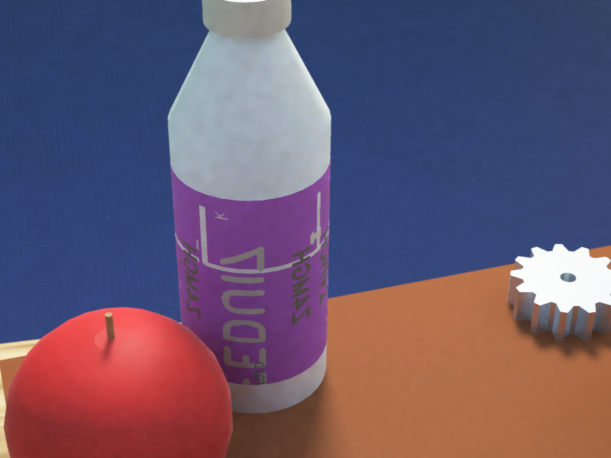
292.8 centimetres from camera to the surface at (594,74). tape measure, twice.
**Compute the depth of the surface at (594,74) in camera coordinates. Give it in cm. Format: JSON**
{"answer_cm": 292.8}

